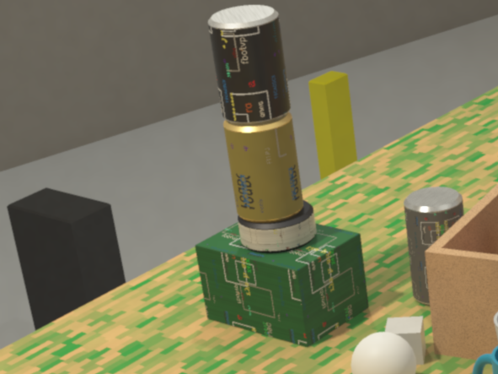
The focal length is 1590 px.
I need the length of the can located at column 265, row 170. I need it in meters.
0.11 metres or so.

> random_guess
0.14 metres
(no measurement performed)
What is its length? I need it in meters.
Approximately 0.11 metres.

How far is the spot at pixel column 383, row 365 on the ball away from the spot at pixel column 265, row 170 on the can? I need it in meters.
roughly 0.27 metres

